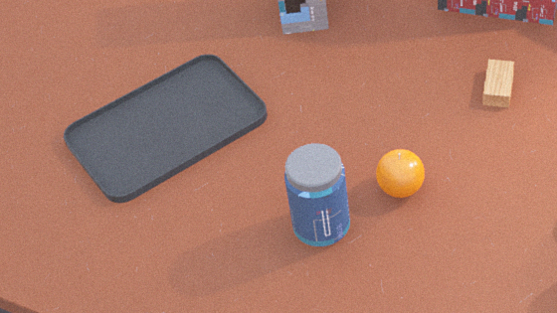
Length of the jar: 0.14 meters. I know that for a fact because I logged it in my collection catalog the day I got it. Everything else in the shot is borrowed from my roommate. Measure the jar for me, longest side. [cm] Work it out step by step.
Physical size = 14.0 cm (as stated)
So the length is 14.0 cm.
